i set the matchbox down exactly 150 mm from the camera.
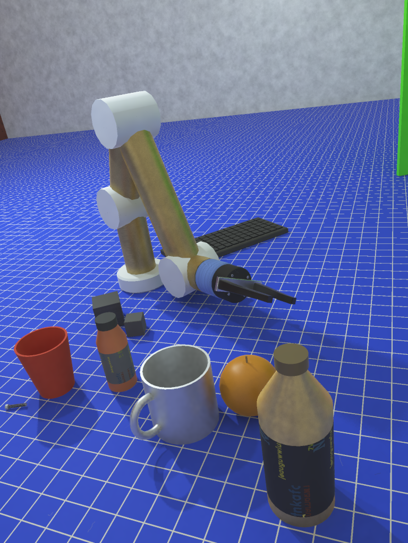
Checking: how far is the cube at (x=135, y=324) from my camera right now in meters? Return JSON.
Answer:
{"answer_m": 0.779}
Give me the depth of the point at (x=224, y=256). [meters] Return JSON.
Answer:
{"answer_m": 1.05}
